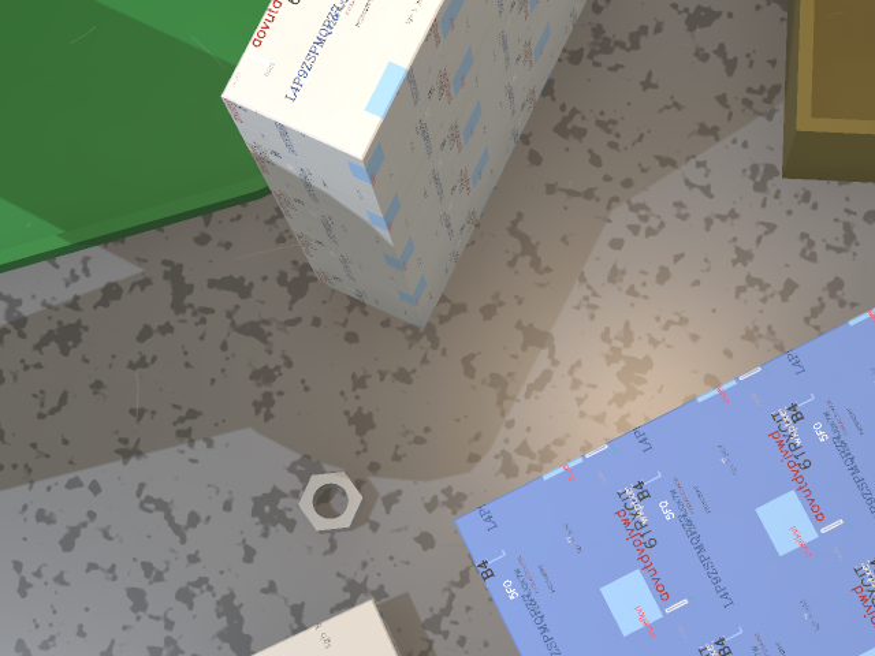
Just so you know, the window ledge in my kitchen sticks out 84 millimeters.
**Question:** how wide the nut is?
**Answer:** 25 millimeters.

